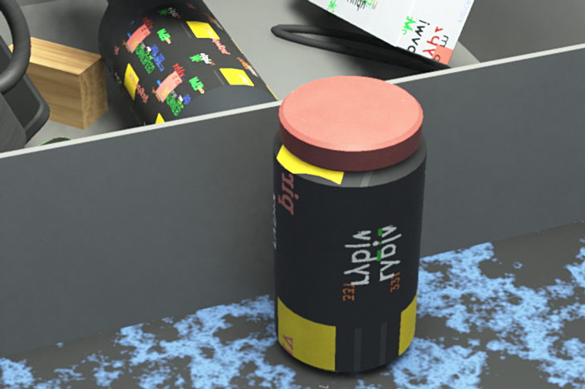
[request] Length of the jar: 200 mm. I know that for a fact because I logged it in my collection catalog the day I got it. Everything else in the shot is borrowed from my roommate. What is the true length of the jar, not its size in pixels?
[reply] 200 mm
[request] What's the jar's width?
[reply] 97 mm
